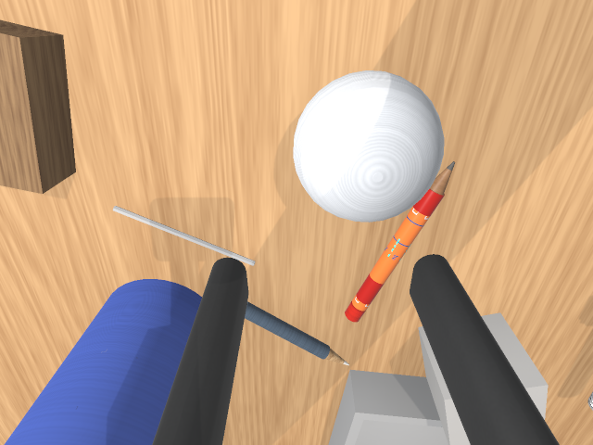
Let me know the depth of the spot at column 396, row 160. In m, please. 0.113 meters
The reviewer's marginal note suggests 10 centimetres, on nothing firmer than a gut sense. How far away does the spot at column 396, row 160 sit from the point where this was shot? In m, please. 0.113 meters
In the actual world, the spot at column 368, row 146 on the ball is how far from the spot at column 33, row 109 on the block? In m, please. 0.13 meters
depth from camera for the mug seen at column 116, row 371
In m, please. 0.156 meters
